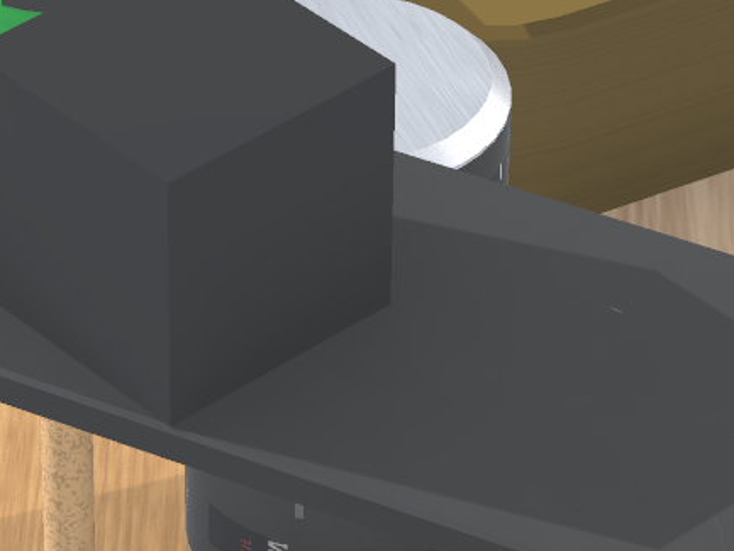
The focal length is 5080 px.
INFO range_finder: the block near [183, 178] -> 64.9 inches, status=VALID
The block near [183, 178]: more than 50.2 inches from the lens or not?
Yes
